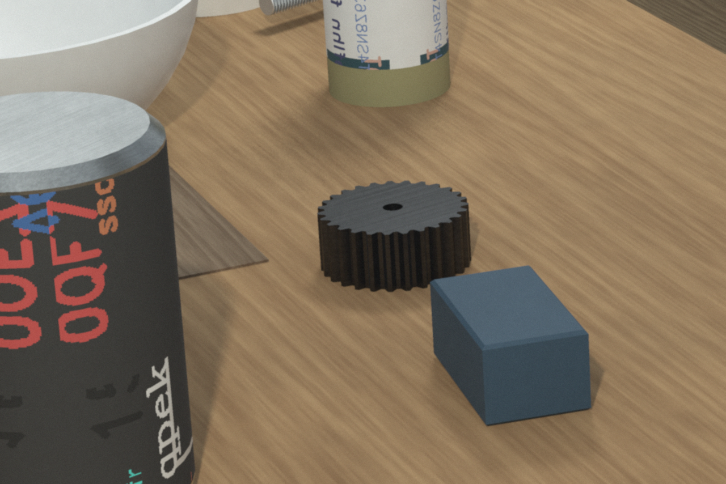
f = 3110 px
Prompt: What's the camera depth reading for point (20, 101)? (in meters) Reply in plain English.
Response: Seen from the camera, point (20, 101) lies at a depth of 0.87 m.

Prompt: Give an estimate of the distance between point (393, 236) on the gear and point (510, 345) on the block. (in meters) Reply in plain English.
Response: The segment joining point (393, 236) on the gear and point (510, 345) on the block has a length of 0.114 m.

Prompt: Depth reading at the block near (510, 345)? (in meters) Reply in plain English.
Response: The distance between the lens and the block near (510, 345) is 0.904 m.

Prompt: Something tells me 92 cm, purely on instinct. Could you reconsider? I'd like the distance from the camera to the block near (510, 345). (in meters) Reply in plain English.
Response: The camera sees the block near (510, 345) at a depth of 0.904 m.

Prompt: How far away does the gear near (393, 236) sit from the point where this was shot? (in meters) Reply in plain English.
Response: The distance between the lens and the gear near (393, 236) is 1.009 m.

